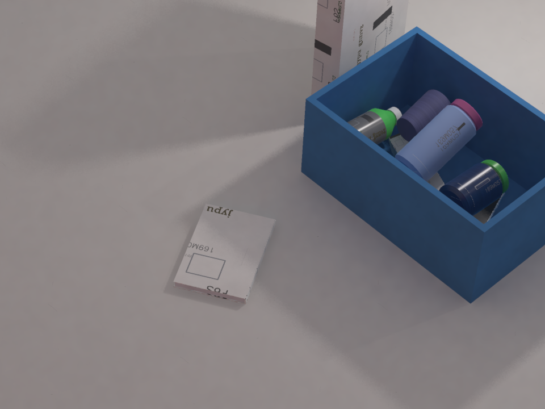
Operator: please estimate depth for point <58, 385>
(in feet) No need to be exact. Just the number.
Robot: 8
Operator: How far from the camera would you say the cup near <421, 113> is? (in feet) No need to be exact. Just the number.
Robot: 9
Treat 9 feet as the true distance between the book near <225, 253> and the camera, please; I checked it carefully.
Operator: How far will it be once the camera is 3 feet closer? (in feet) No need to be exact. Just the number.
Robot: 6
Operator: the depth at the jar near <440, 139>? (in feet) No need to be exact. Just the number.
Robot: 9
